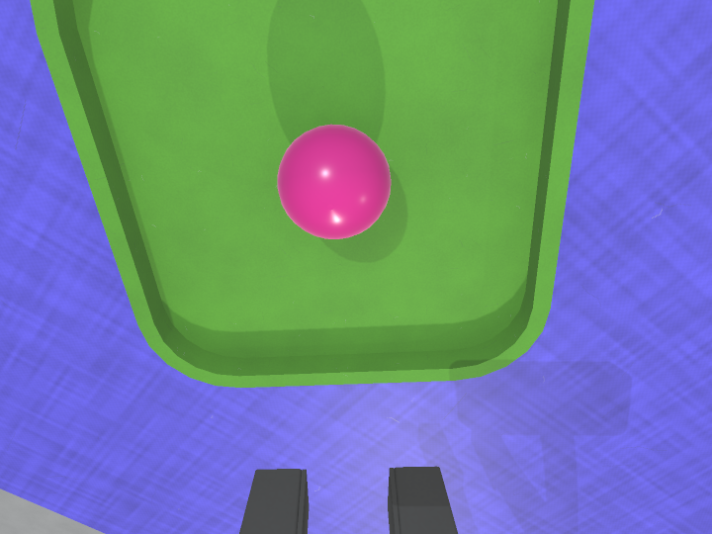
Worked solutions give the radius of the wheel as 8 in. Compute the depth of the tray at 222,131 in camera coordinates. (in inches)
8.6 in
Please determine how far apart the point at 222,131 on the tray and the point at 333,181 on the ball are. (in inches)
2.5 in
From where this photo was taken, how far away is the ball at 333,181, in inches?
7.3 in
